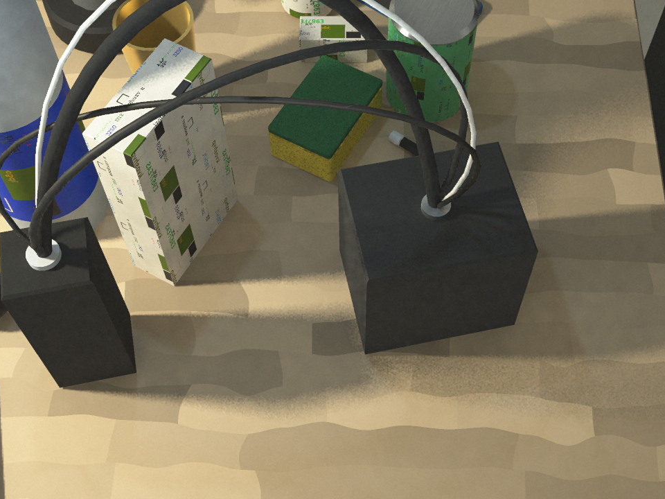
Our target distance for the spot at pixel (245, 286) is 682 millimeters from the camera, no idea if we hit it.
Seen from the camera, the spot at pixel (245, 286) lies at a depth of 793 millimeters.
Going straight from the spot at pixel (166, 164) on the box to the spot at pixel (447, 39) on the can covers 254 millimeters.
